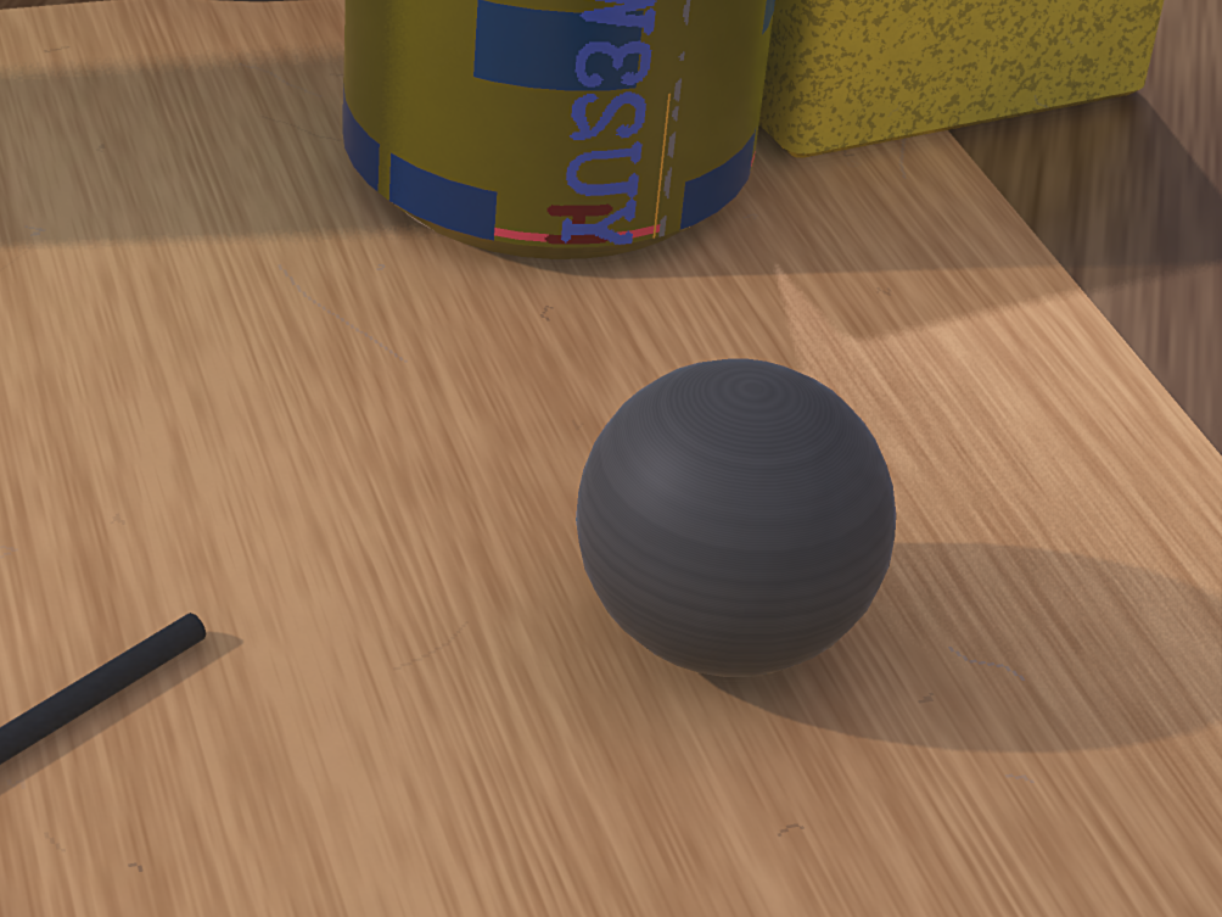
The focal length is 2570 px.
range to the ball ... 30 centimetres.
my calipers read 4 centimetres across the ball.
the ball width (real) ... 4 centimetres.
